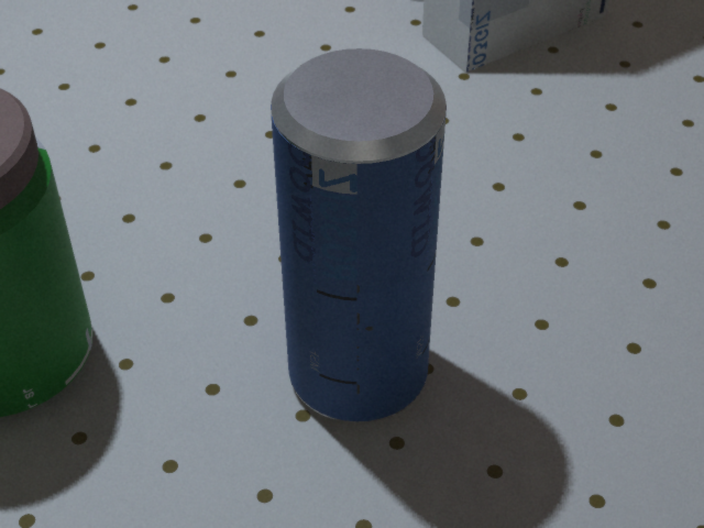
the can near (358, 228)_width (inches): 2
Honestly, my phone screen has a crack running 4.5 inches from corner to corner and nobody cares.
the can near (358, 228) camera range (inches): 13.7
